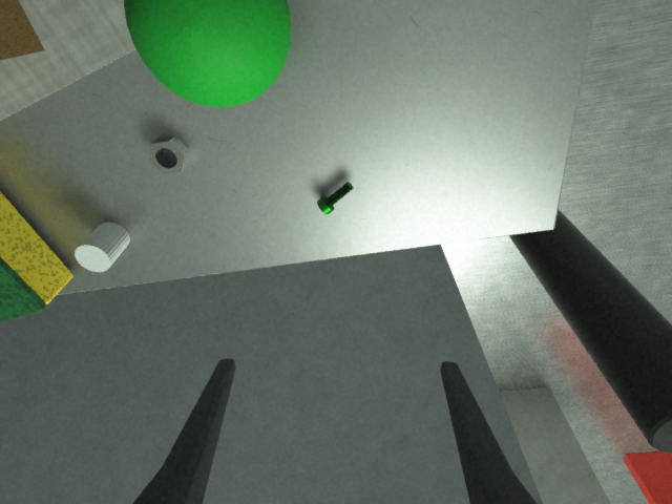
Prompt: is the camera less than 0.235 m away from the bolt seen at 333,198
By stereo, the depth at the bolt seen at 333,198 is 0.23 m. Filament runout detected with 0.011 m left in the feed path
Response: Yes.

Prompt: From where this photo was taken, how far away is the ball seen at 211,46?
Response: 0.133 m.

